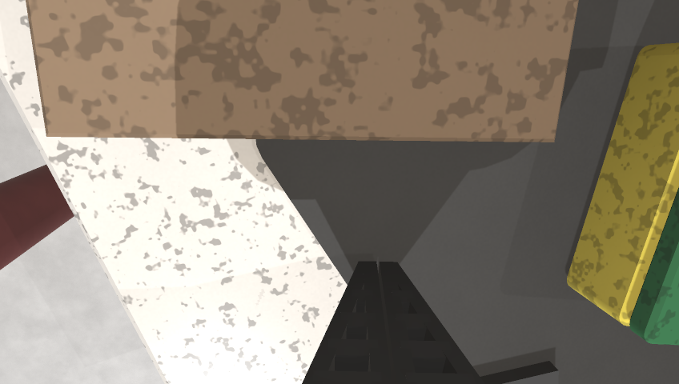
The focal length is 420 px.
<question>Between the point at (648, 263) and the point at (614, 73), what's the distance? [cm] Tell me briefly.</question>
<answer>4.7 cm</answer>
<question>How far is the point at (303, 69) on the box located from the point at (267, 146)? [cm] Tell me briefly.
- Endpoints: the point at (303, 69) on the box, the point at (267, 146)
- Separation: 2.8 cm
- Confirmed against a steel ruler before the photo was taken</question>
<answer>The stated value is 2.8 cm.</answer>
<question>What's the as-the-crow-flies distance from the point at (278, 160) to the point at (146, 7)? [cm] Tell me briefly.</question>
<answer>4.2 cm</answer>
